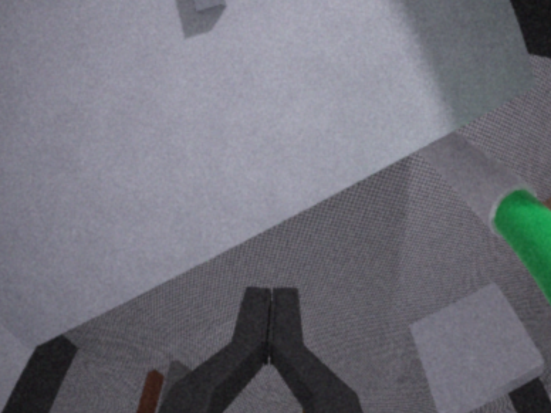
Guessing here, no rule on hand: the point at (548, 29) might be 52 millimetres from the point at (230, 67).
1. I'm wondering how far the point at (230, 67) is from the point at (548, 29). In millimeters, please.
465
